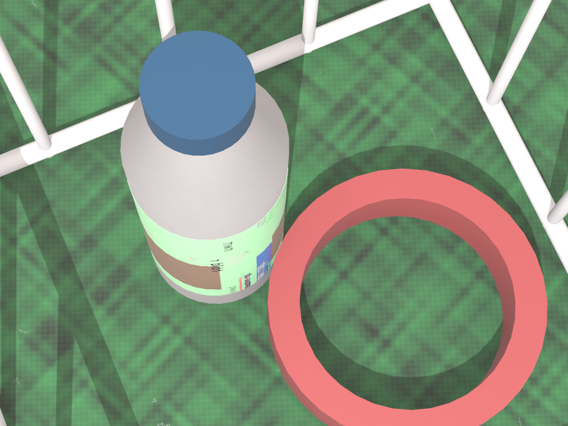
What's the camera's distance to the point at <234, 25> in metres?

approximately 0.502 m

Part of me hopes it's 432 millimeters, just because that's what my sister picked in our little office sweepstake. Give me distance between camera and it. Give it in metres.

approximately 0.502 m

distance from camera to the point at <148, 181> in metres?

approximately 0.358 m

